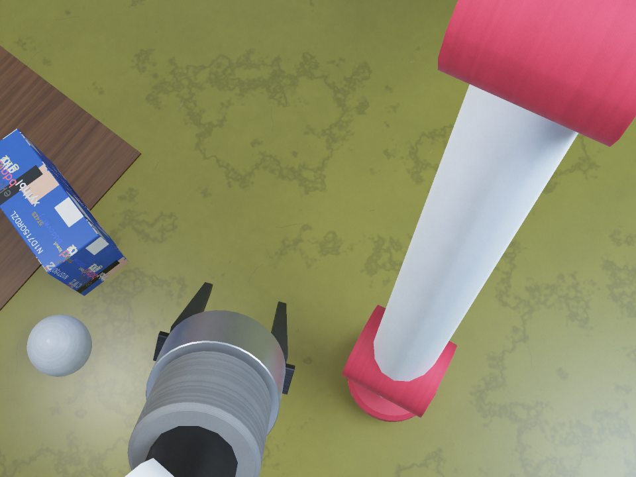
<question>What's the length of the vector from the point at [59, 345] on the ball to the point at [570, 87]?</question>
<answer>21.5 in</answer>
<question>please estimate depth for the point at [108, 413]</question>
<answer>27.9 in</answer>
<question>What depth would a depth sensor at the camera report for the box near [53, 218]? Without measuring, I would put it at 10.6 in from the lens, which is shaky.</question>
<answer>26.1 in</answer>
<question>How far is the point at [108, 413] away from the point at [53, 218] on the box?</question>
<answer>7.5 in</answer>
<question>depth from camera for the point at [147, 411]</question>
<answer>15.8 in</answer>
